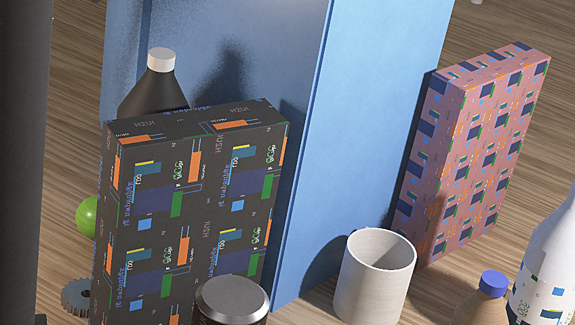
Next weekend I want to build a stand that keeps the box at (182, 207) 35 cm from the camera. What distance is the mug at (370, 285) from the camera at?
123 cm
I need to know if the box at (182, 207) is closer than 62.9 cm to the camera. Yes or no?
no
